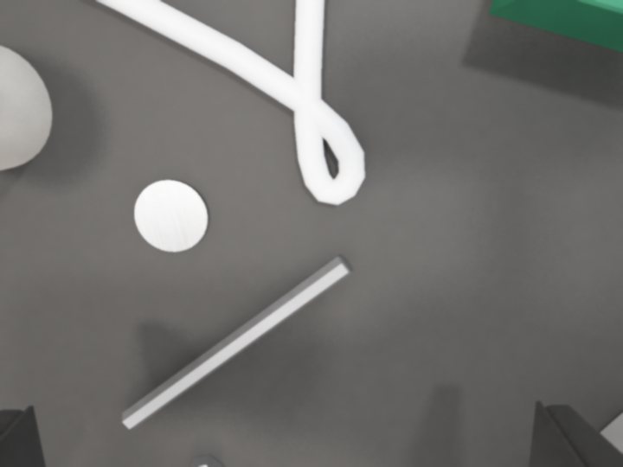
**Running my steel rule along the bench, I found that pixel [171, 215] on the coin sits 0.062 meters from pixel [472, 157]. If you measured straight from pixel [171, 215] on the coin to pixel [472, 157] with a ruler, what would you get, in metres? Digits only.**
0.062

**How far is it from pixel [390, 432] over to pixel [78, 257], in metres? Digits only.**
0.081

